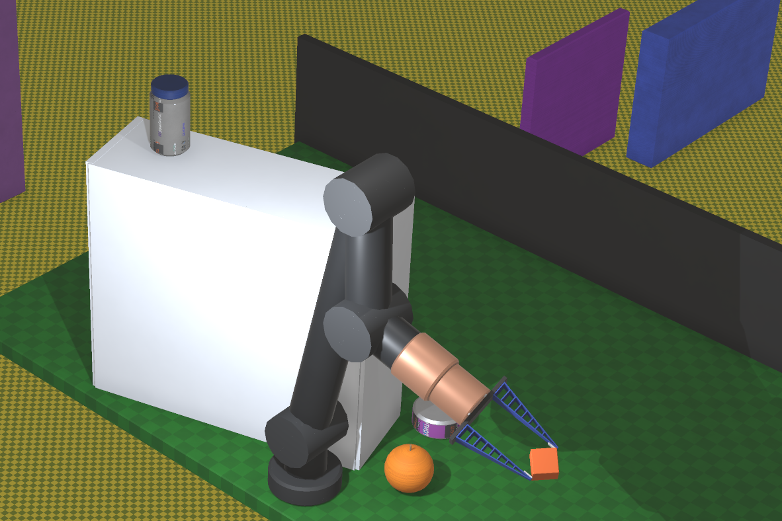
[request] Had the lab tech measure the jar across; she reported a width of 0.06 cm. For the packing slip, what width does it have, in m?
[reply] It looks closer to 0.06 m, so I'd double-check that 0.06 cm.
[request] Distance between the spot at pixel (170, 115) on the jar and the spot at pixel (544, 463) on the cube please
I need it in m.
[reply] 0.78 m
